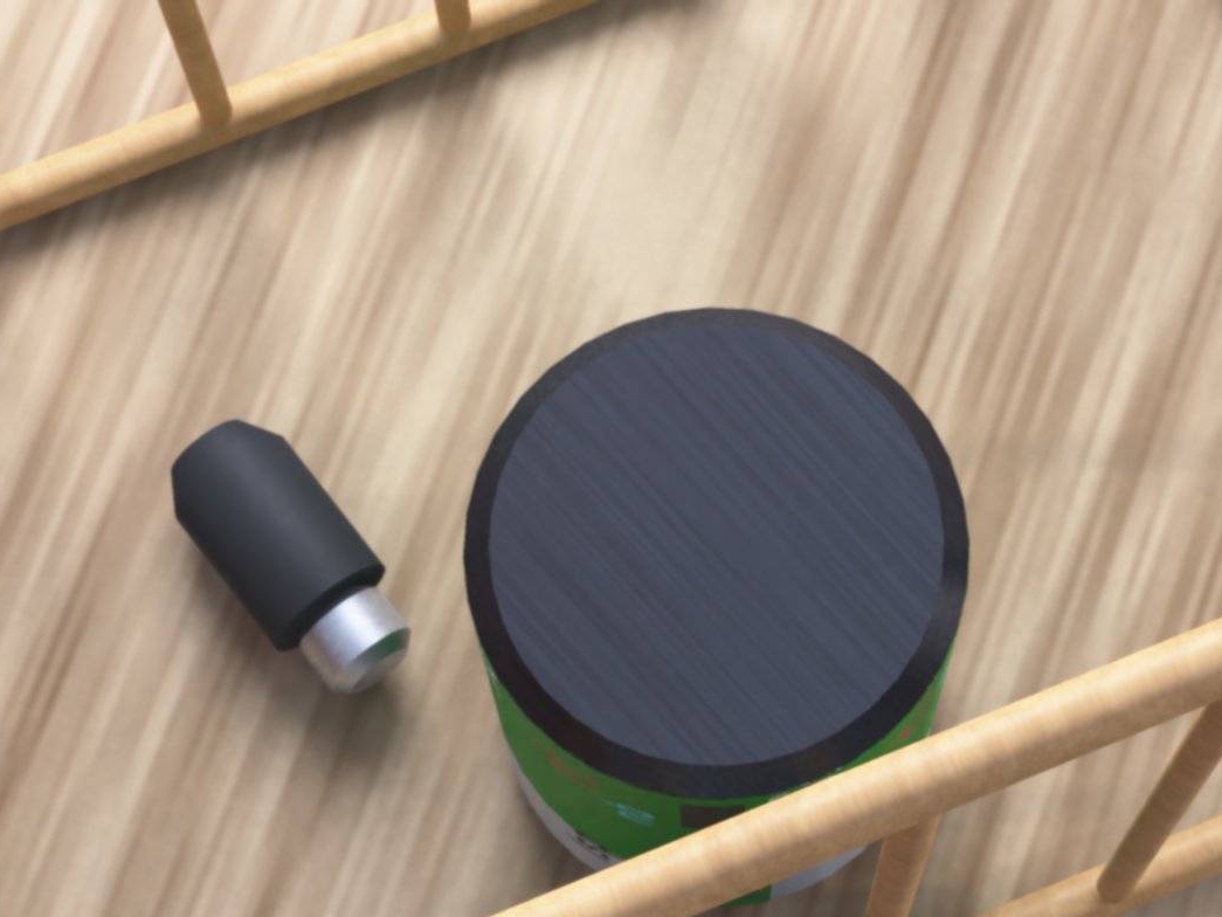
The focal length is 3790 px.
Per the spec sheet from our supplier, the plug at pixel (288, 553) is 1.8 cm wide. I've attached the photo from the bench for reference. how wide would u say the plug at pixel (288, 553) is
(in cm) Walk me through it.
Actual size: about 1.8 cm (from the question)
Answer: 1.8 cm
